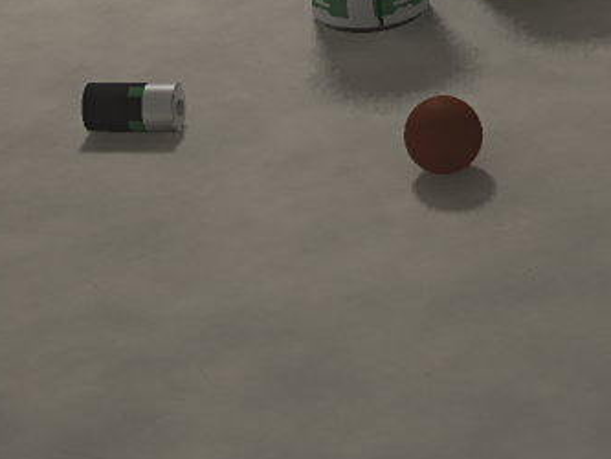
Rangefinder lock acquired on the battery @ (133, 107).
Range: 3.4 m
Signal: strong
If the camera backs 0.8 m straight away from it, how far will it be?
Going by the figure you gave, it's 4.2 m.
